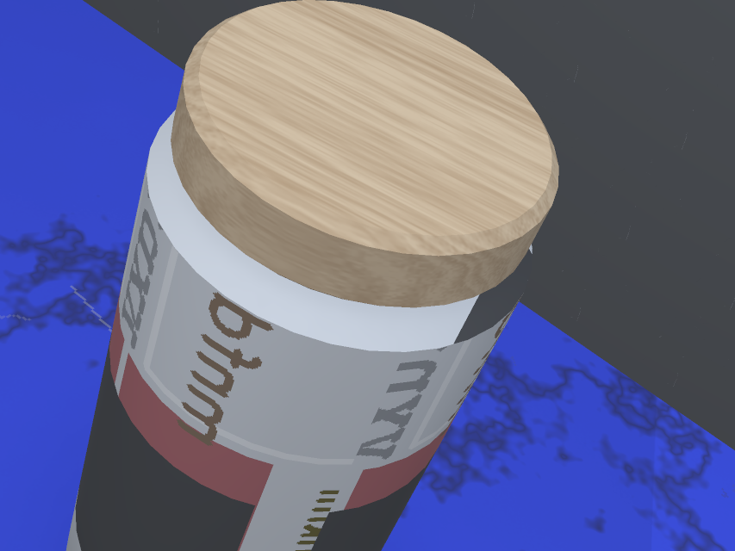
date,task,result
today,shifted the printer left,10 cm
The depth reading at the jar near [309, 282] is 17 cm.
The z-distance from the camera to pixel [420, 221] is 17 cm.
